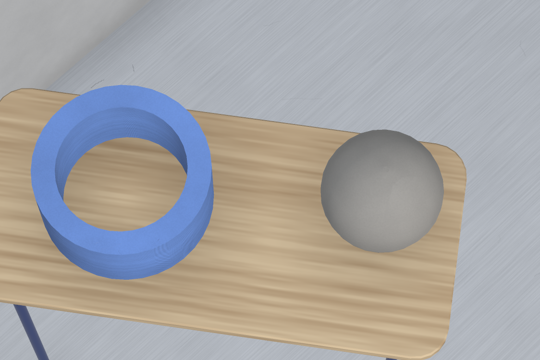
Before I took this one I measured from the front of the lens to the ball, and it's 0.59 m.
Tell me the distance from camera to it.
0.59 m

